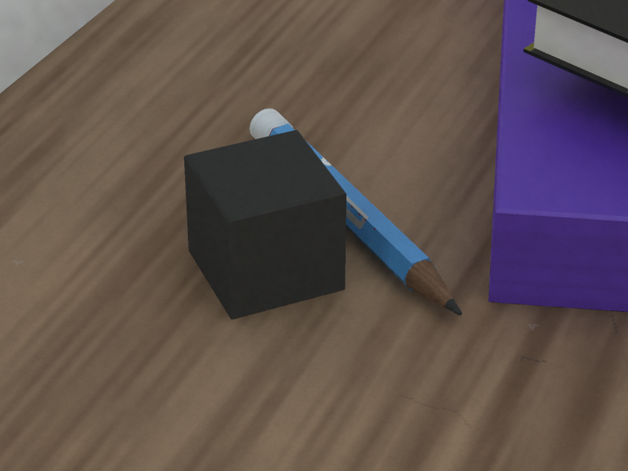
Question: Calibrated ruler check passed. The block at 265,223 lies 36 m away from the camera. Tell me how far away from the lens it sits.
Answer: About 0.385 m, going by the photo. Is 36 m a typo?

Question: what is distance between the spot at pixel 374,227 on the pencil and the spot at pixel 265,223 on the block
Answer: 0.037 m

